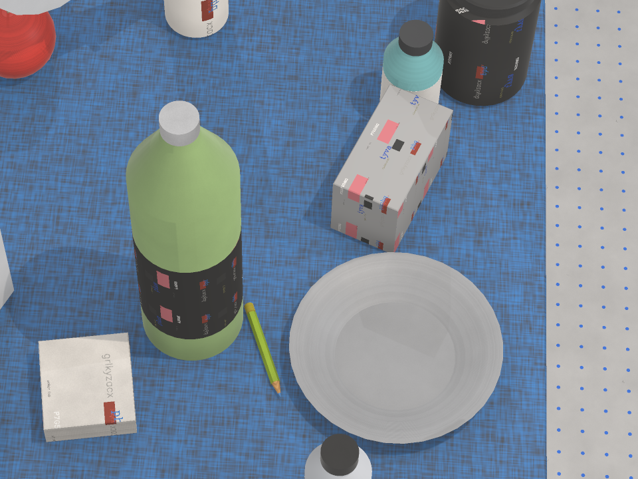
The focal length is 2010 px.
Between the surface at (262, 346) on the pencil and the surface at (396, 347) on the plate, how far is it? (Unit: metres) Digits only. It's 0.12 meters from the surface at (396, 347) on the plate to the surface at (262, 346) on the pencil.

0.12

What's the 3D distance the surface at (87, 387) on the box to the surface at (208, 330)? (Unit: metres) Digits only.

0.12

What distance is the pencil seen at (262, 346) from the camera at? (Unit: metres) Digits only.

1.79

